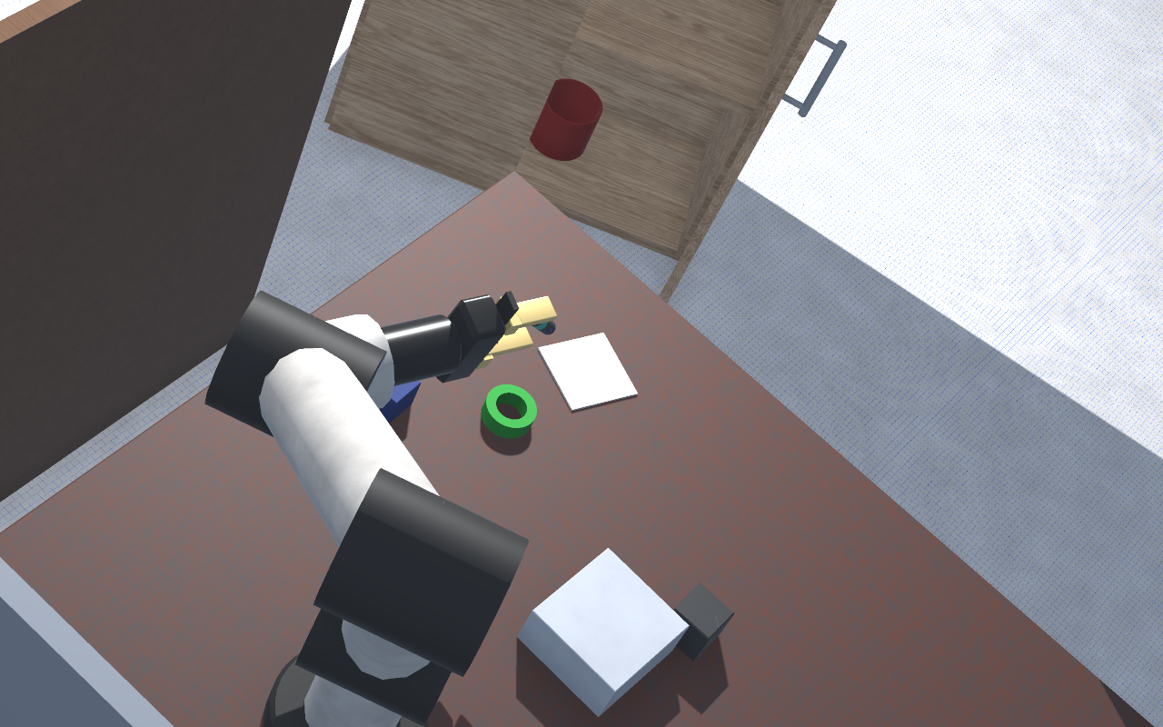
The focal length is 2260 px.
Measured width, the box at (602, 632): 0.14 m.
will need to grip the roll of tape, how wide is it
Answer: Approx. 0.06 m
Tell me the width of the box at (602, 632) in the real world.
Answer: 0.14 m
